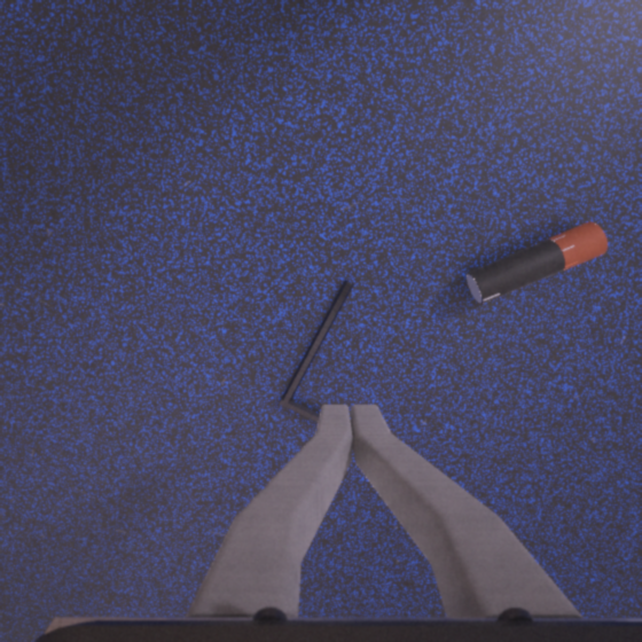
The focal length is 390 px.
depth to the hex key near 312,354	22.4 cm
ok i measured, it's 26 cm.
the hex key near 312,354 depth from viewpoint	26 cm
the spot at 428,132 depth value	22.9 cm
